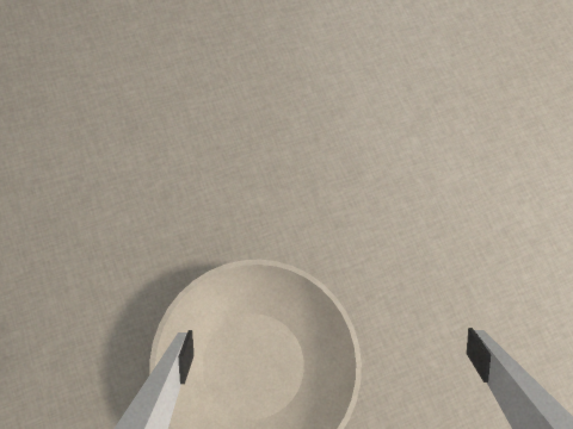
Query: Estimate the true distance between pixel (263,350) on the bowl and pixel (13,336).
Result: 14.5 cm
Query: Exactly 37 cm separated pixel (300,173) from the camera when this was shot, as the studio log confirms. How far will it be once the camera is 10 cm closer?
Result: 27 cm
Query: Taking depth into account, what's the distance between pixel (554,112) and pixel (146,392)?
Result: 39.2 cm
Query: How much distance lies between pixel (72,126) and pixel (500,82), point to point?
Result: 31 cm
